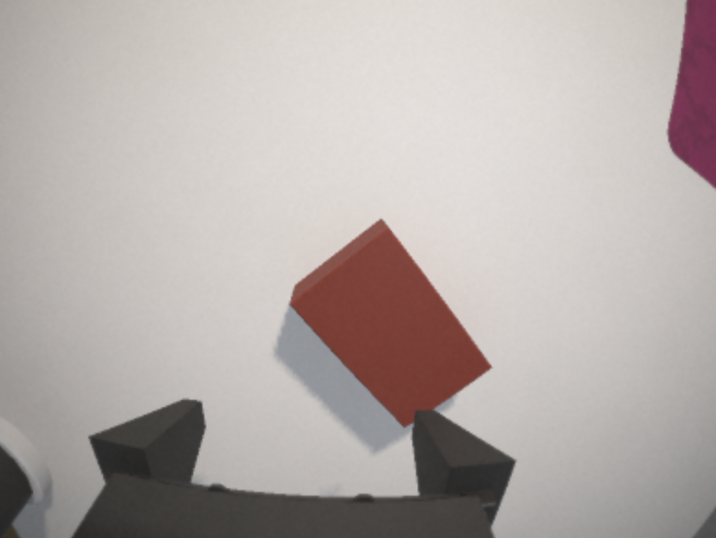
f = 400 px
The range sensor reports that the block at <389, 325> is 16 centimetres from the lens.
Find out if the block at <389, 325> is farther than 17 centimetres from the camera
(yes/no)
No.
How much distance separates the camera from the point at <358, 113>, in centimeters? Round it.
About 16 centimetres.
